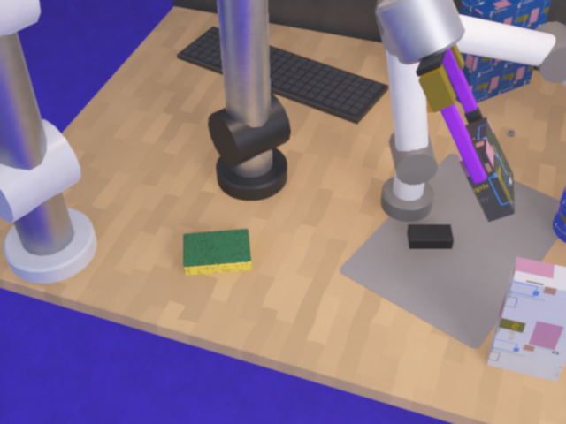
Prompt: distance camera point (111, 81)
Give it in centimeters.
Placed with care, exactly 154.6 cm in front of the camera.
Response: 154.6

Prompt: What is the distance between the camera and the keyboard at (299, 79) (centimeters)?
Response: 151.3

